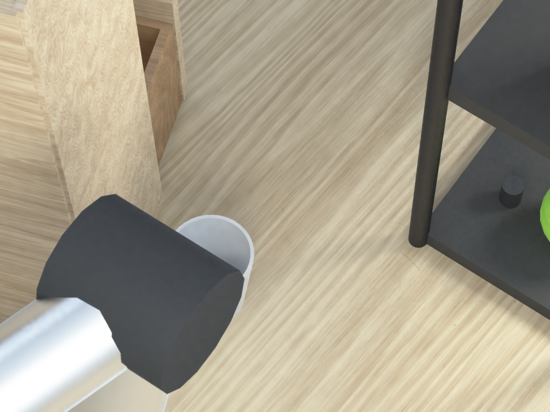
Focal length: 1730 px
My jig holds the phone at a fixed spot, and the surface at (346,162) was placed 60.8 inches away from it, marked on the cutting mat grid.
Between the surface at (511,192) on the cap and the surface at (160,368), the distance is 21.3 inches.
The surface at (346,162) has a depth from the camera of 60.8 inches.
